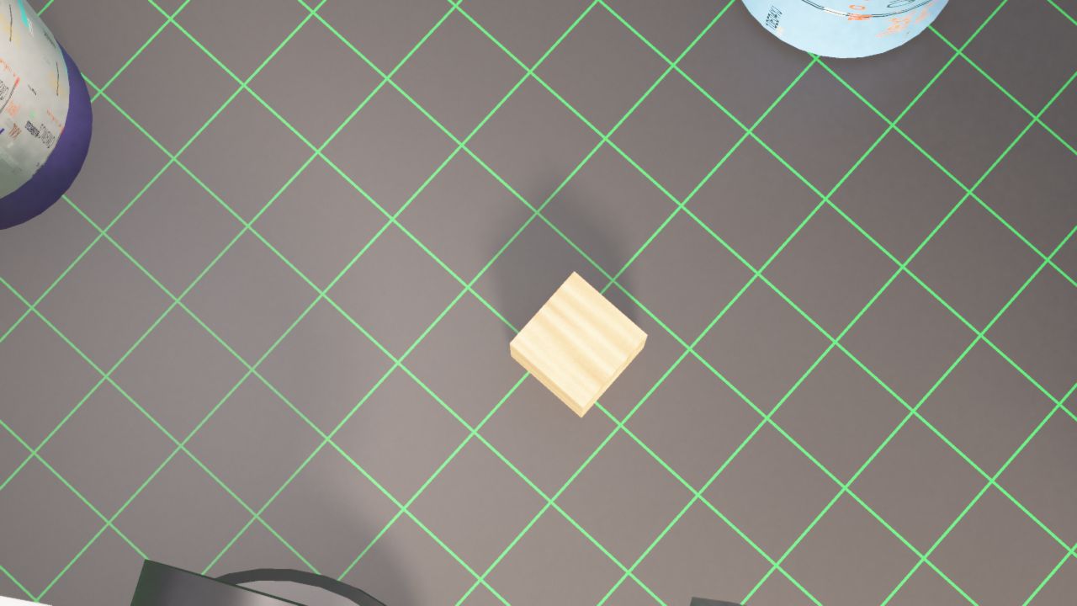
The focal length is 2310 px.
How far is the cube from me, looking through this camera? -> Approx. 0.752 m.
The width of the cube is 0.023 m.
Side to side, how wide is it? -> 0.023 m.
